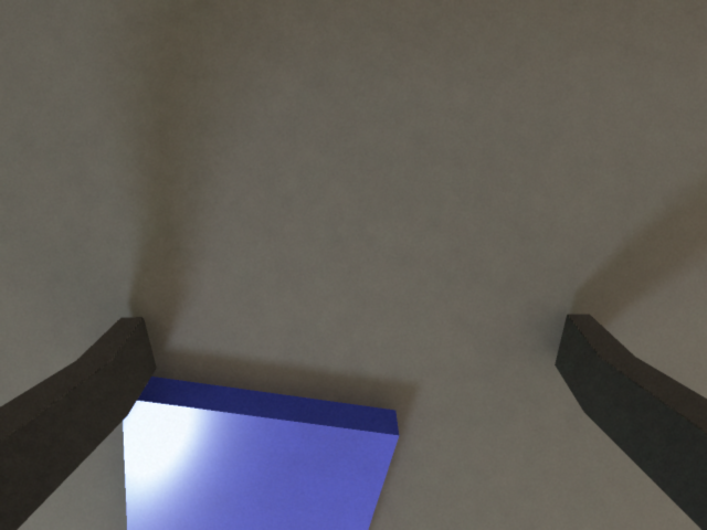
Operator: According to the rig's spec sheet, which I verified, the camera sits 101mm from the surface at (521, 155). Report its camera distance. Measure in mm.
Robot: 101
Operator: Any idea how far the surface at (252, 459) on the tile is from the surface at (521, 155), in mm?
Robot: 107
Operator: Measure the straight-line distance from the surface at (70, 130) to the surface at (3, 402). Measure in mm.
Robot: 86
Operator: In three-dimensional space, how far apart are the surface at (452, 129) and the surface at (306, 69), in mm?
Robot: 33
